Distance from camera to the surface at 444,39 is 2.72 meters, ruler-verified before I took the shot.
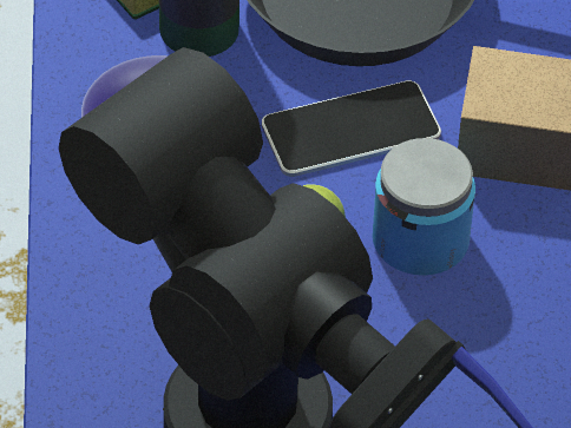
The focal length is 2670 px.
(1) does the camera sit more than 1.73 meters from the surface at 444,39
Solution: Yes.
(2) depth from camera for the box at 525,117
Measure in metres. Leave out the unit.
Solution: 2.54
